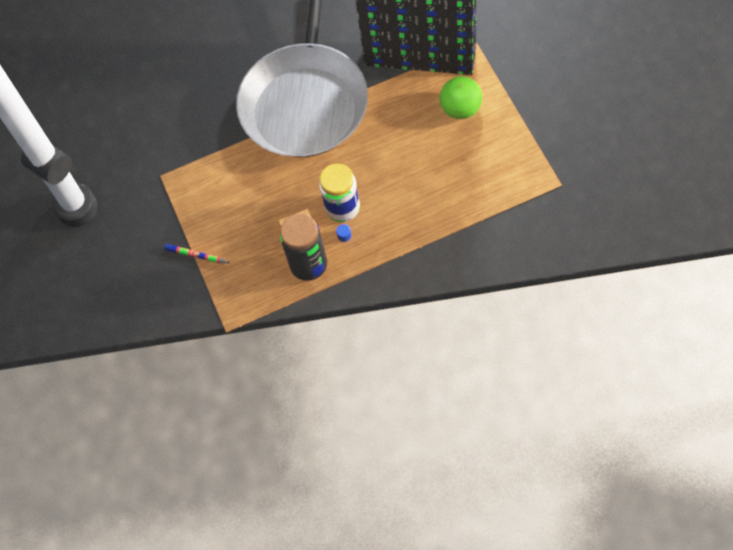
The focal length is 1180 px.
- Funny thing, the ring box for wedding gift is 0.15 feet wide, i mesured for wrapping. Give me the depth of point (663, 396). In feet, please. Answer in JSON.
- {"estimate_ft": 9.2}
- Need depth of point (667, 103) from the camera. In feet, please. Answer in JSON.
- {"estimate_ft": 6.9}
